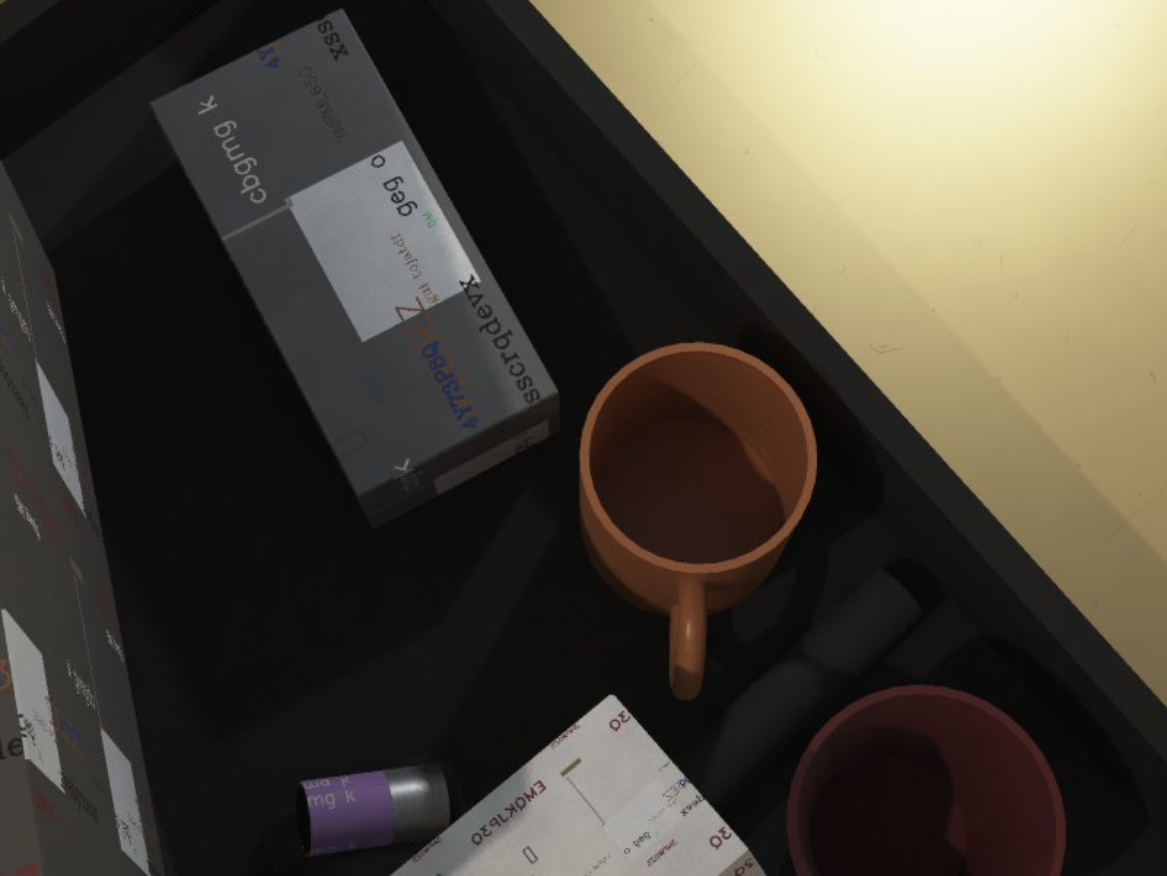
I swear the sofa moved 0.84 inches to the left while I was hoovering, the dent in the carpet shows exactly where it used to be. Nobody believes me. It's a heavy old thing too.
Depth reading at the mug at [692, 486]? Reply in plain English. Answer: Estimated at 28.6 inches.
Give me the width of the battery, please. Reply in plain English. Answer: Maybe 1 inch.
